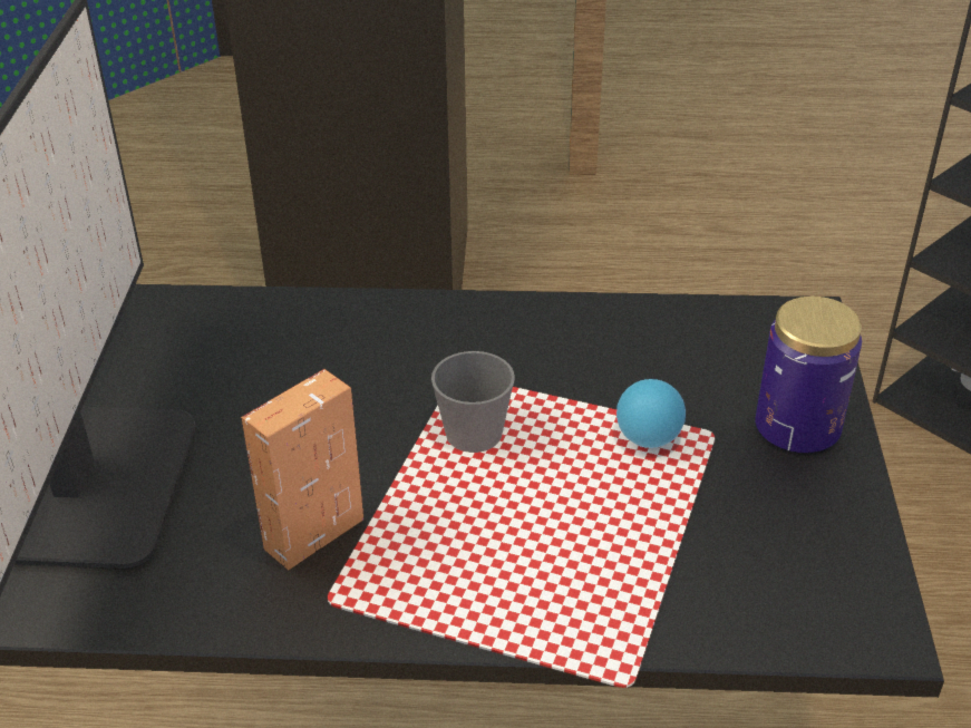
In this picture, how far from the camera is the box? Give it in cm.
117.8 centimetres
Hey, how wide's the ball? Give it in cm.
6.8 centimetres
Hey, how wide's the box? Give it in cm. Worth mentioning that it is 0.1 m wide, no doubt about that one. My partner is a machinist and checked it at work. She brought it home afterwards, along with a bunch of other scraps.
10 centimetres
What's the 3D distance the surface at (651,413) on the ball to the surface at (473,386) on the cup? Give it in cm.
18.8 centimetres
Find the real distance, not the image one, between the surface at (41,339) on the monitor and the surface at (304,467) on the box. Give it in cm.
25.5 centimetres
